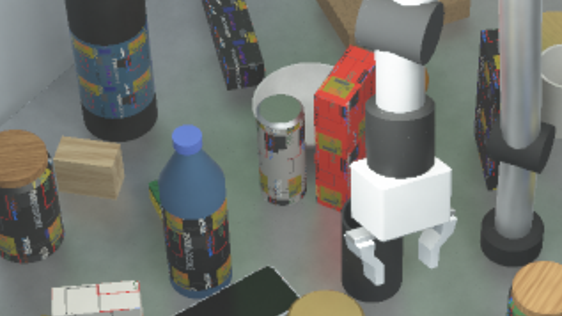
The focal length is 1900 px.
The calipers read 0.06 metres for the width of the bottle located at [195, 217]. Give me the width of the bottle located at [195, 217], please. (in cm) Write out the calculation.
Actual size ≈ 6.0 cm (as stated)
So the width is 6.0 cm.
